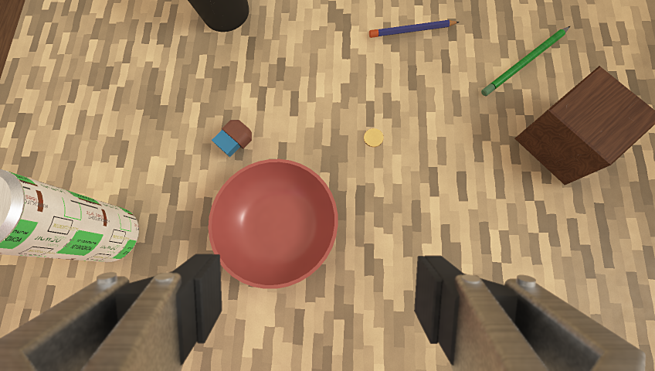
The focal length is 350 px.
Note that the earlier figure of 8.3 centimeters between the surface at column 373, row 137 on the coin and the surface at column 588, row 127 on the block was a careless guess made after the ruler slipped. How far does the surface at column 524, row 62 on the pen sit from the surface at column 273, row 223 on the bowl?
About 30.4 centimeters.
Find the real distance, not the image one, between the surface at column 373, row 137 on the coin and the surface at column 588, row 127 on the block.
17.9 centimeters
